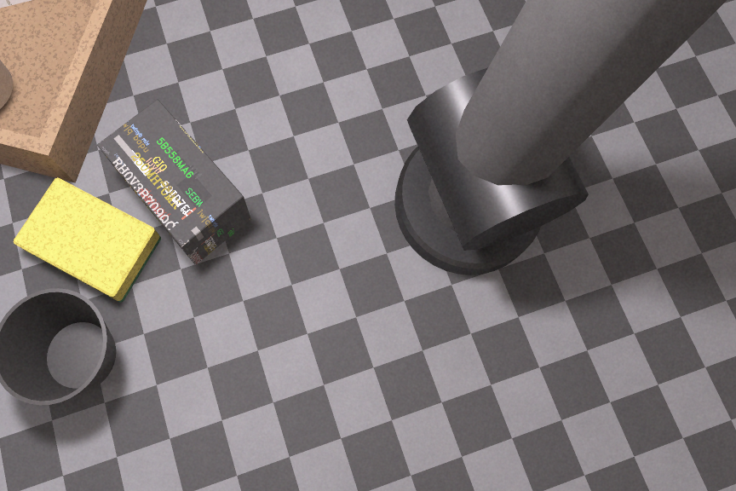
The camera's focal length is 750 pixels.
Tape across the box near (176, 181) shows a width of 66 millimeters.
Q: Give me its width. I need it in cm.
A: 6.6
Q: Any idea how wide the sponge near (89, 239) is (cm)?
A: 6.9
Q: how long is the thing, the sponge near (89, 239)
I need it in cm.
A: 11
